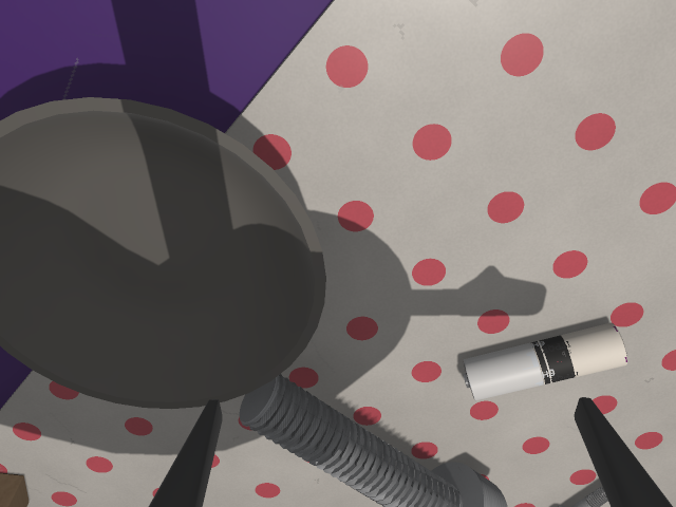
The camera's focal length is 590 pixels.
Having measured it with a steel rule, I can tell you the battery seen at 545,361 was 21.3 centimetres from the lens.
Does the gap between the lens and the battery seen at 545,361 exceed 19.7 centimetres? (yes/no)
Yes
